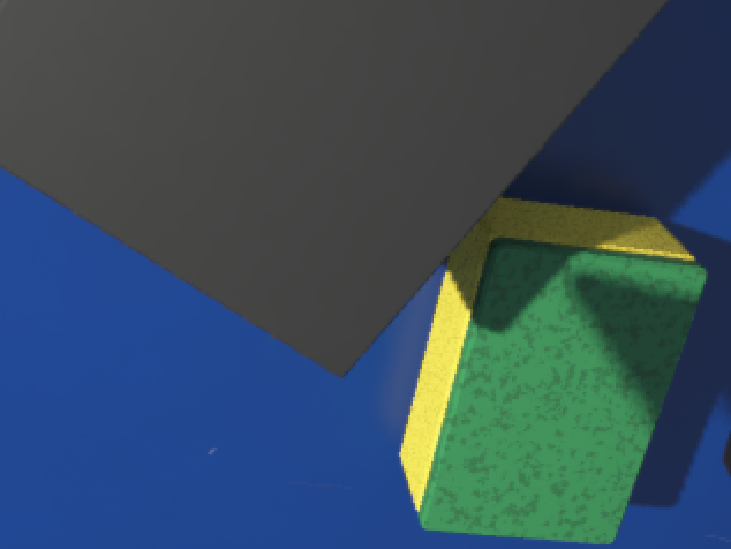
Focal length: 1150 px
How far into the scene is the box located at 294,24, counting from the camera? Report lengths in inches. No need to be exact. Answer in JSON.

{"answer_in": 8}

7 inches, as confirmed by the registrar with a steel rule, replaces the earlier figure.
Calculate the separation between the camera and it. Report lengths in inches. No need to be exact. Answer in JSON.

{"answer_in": 7}

